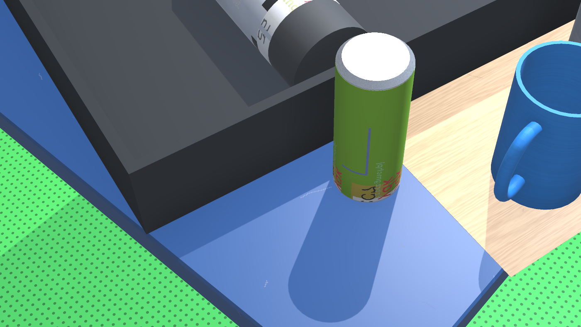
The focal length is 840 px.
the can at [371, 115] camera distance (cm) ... 56
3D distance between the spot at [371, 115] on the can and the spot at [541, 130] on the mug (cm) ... 12
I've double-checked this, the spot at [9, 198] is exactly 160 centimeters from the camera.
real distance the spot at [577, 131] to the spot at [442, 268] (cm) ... 13
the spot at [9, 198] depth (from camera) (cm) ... 160
